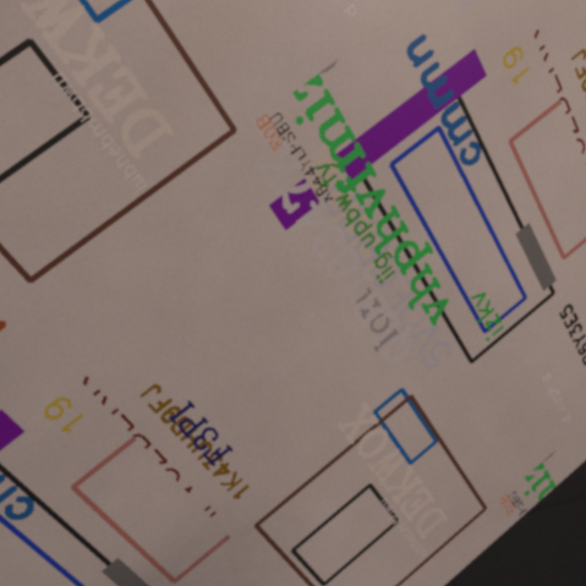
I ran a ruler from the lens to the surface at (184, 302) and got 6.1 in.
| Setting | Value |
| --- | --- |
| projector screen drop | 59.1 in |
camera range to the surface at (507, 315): 7.6 in
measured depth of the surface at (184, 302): 6.1 in
